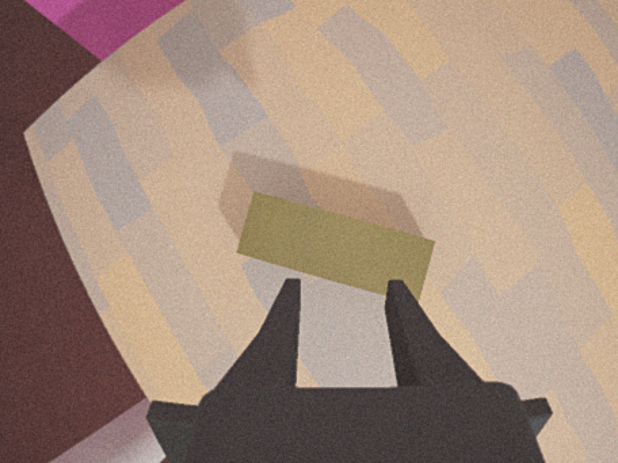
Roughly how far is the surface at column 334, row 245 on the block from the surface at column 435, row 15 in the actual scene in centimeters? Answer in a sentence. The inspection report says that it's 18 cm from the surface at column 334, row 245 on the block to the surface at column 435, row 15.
It's 18 cm, as stated.
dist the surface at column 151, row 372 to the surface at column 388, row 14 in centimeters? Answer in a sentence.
I get 29.9 cm.
